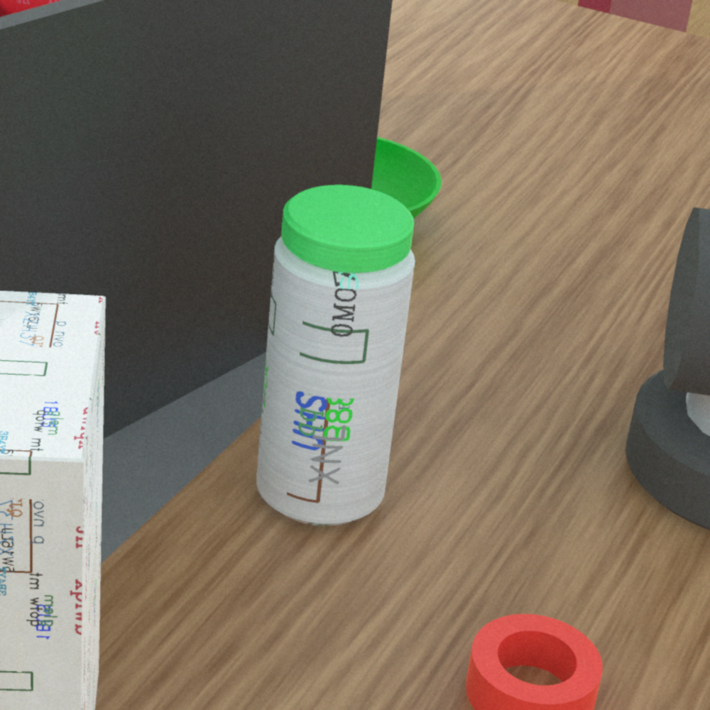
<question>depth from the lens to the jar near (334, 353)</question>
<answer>690 mm</answer>
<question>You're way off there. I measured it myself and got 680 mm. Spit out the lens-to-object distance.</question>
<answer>680 mm</answer>
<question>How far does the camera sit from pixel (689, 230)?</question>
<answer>764 mm</answer>
